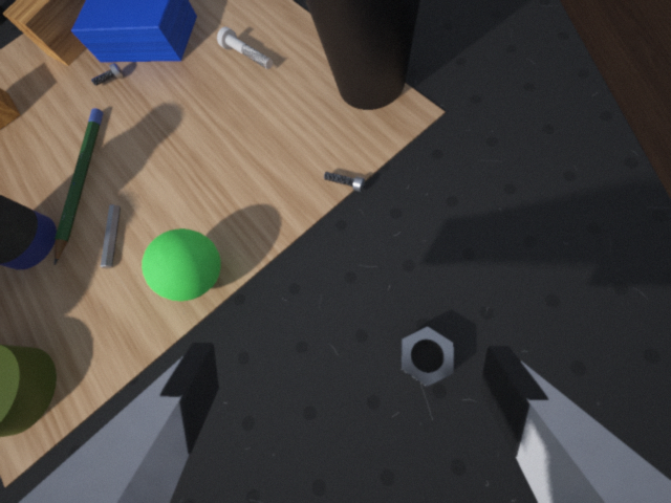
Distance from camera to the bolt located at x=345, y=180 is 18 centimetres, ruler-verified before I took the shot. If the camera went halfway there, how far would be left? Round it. Going by the figure you gave, it's 9 centimetres.
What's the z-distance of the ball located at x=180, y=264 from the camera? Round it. The camera is 15 centimetres from the ball located at x=180, y=264.
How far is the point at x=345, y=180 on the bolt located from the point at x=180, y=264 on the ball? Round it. Straight line: 9 centimetres.
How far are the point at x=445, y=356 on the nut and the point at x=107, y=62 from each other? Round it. I get 28 centimetres.
